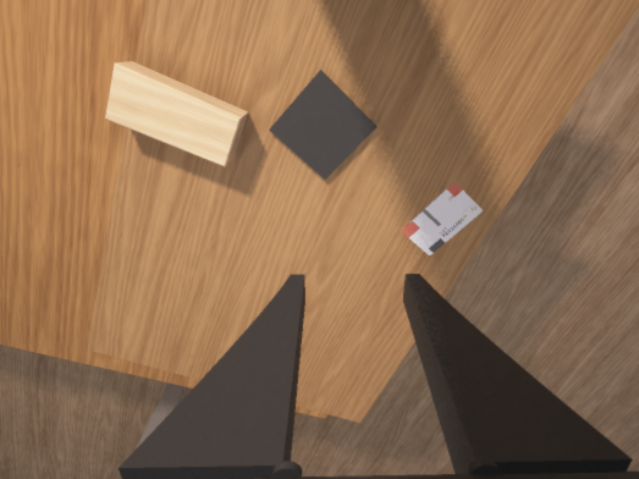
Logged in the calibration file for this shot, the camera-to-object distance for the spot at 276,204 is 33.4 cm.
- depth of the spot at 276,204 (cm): 33.4
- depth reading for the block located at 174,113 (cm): 27.3
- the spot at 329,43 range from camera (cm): 27.1
